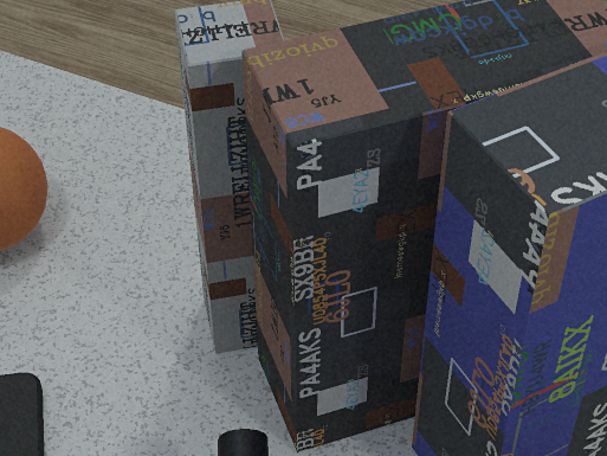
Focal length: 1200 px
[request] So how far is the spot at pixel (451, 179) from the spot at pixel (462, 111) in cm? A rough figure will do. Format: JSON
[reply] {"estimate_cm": 3}
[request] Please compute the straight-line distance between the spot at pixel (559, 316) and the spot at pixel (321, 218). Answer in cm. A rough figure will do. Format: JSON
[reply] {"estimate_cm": 10}
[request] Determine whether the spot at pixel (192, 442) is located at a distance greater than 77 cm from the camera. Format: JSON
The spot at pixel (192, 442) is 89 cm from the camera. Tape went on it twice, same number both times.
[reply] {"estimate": true}
